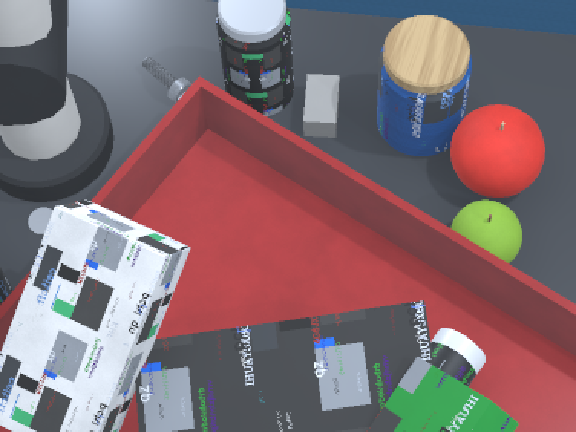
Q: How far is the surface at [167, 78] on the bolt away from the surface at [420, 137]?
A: around 24cm
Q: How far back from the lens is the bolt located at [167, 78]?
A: around 127cm
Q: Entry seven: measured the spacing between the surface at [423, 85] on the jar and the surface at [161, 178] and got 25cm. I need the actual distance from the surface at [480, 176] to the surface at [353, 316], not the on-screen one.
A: around 18cm
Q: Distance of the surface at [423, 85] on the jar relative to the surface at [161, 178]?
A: 25cm
